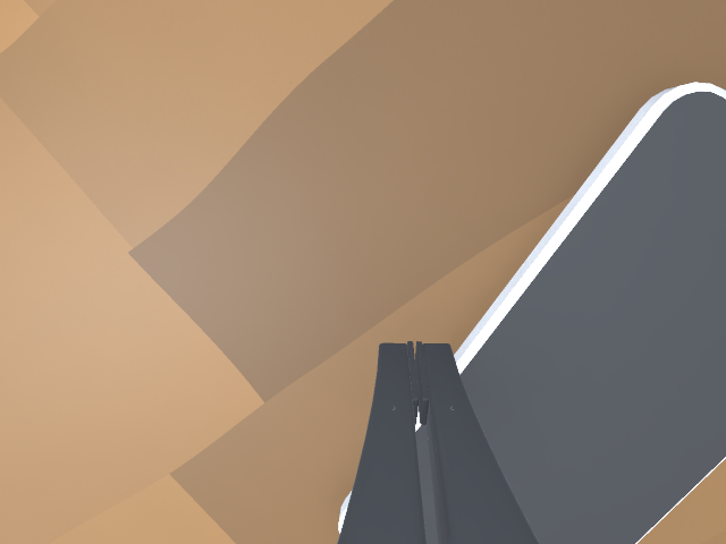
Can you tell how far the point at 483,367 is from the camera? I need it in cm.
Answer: Roughly 11.2 cm.
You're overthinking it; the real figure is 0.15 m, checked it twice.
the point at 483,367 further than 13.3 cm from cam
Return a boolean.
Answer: True
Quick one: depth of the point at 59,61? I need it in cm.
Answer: Roughly 14.6 cm.
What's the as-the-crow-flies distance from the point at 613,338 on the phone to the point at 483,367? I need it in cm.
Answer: Roughly 4.3 cm.
